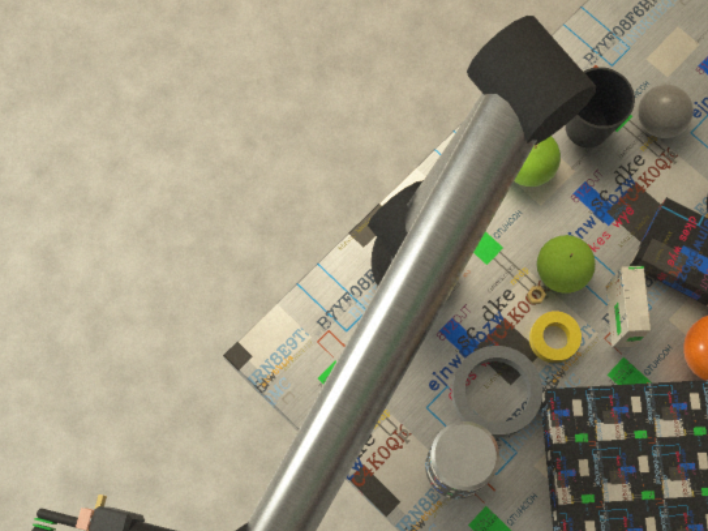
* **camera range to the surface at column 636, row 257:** 4.7 ft
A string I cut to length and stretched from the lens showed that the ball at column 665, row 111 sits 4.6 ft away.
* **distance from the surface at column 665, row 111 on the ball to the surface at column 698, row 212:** 0.4 ft
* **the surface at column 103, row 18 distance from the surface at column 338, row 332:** 4.1 ft
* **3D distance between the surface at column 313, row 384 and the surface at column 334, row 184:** 3.2 ft
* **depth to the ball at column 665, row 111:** 4.6 ft
